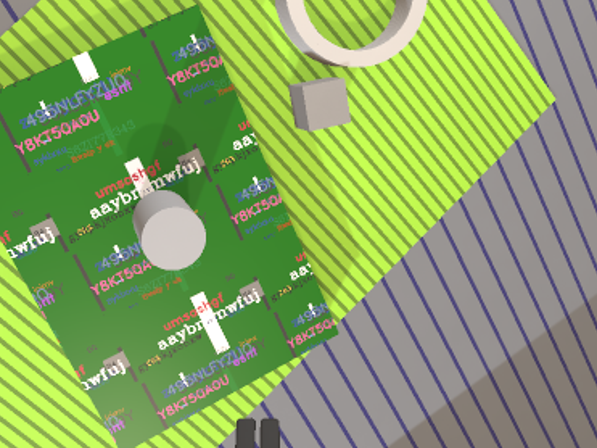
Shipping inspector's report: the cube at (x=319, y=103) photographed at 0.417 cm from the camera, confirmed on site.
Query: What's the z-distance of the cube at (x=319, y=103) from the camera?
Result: About 0.417 metres, going by the photo. Is 0.417 cm a typo?
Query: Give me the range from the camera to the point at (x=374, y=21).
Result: about 0.446 metres
